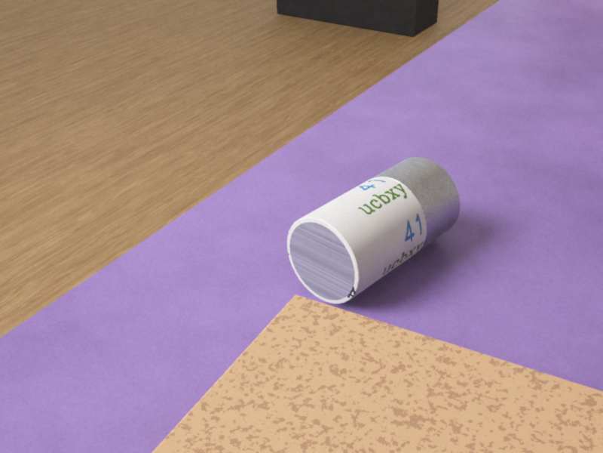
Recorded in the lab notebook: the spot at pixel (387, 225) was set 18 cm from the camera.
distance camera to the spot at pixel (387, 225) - 18 cm
